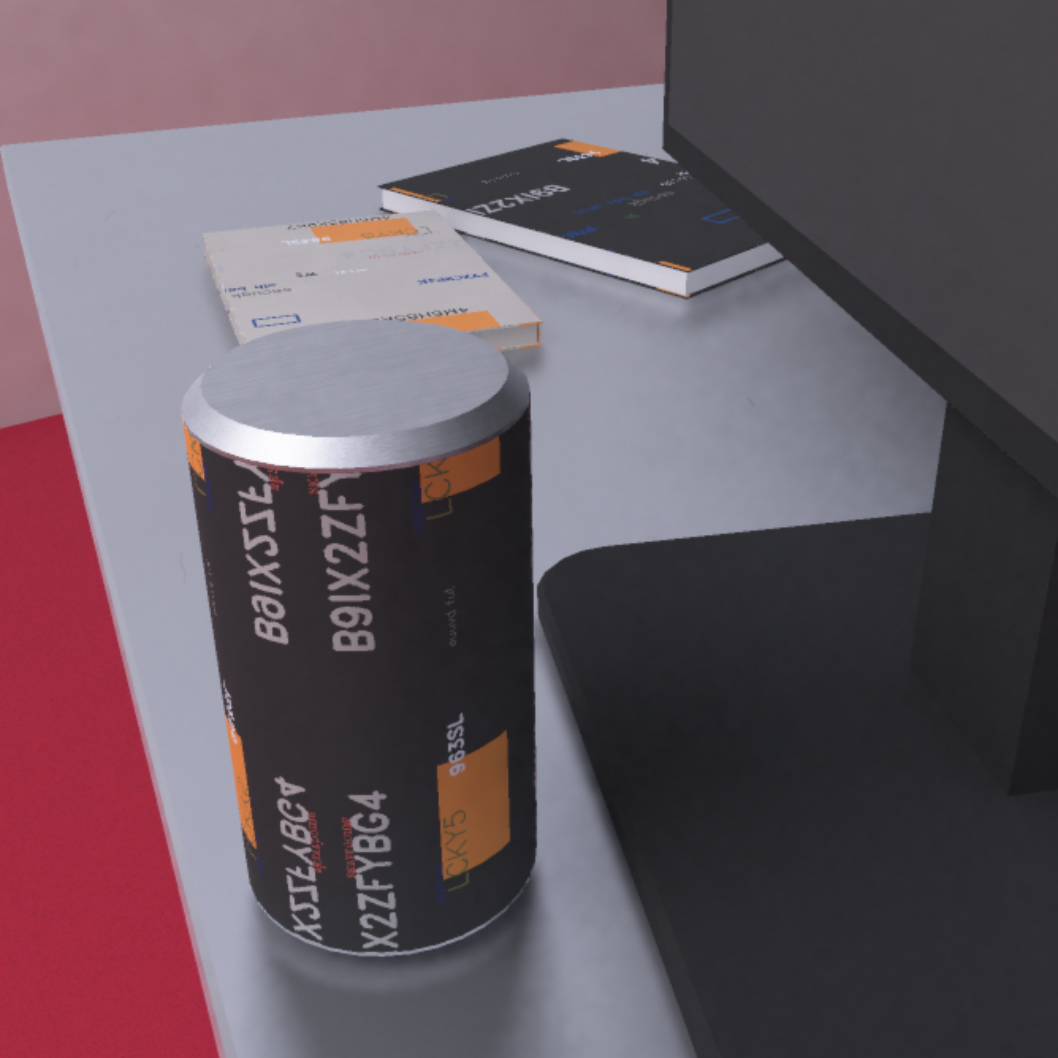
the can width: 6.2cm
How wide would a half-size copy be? 3.1cm
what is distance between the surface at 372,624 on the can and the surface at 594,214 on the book 51.7cm
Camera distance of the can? 25.2cm
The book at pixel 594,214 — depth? 73.2cm
